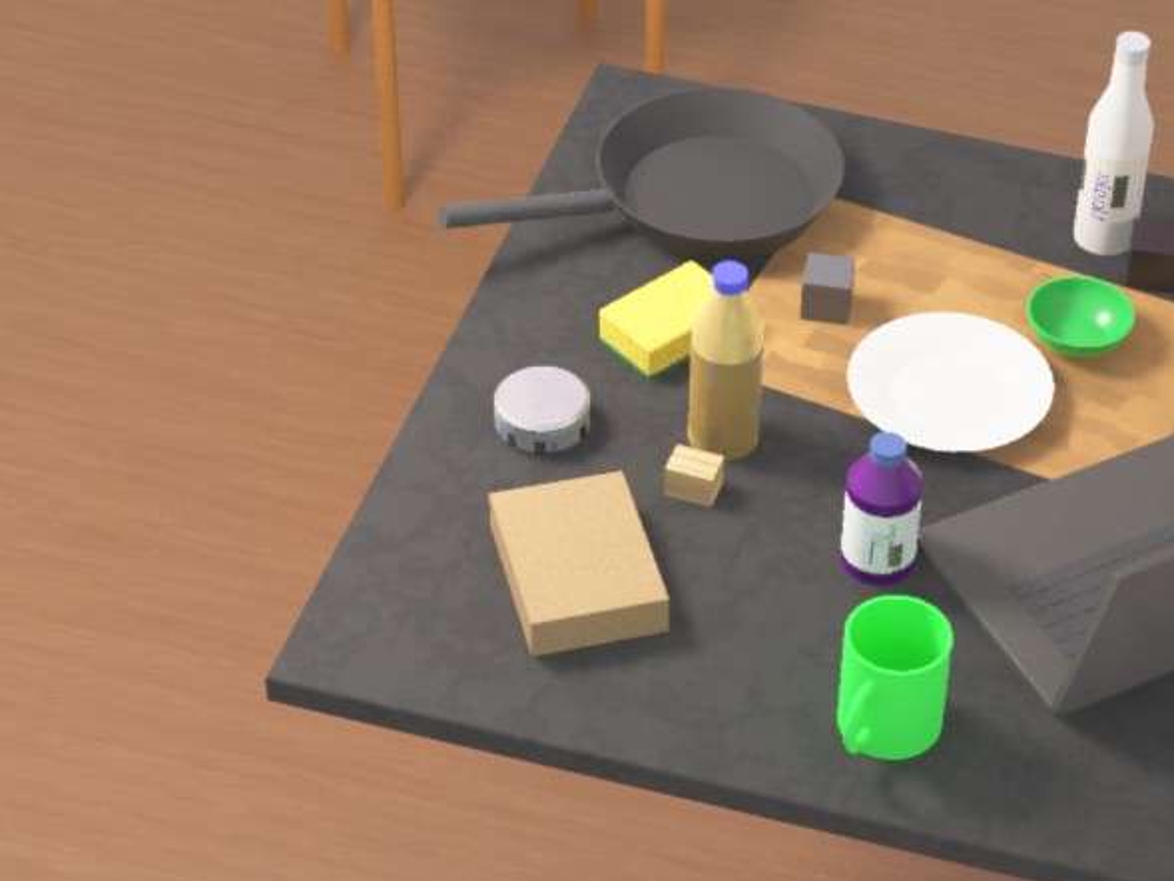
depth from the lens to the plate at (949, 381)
Roughly 2.77 m
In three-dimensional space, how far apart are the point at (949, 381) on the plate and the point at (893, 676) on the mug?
Roughly 0.47 m
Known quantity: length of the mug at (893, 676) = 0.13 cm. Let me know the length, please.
About 0.13 m, going by the photo. Is 0.13 cm a typo?
